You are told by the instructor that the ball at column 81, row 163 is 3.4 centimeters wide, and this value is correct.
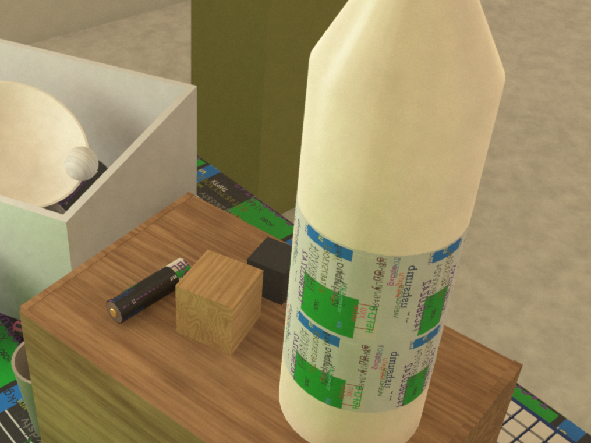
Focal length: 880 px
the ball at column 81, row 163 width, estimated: 3.4 centimeters
